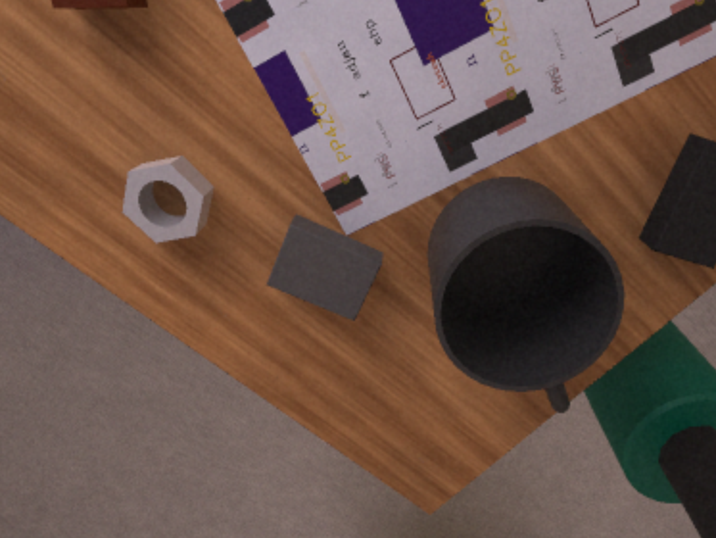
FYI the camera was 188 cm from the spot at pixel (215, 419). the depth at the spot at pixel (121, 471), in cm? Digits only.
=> 198
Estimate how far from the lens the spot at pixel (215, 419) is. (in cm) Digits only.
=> 188
